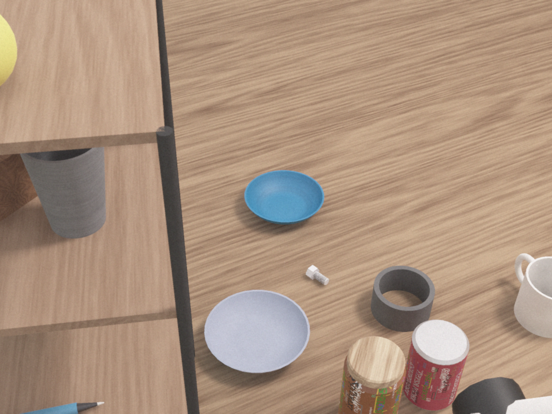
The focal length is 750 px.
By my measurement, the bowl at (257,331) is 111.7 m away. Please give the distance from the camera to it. About 111.7cm, going by the photo. Is 111.7 m a typo?
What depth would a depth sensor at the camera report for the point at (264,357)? Around 108.2cm
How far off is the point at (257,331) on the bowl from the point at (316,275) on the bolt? Around 14.1cm
